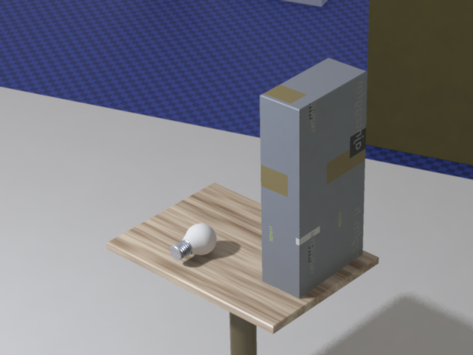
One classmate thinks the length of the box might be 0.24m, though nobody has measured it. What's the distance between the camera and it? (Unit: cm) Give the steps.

Real size ≈ 18.7 cm
Endpoints: (308, 292), (314, 65)
Apparent size = √((314 − 308)² + (292 − 65)²) = 227 px
Focal length ≈ 1610 px
Depth = focal length × real size ÷ apparent size = 1610 × 18.7 ÷ 227 = 132.6 cm
